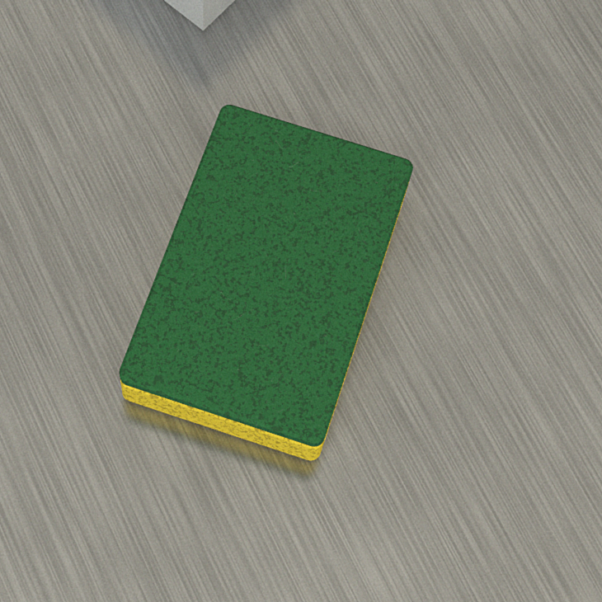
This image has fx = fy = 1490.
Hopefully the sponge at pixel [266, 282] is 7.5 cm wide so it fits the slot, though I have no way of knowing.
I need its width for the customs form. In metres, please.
Just about 0.074 m.
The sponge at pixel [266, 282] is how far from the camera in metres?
Looks like 0.527 m.
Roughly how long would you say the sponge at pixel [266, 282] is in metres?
About 0.117 m.
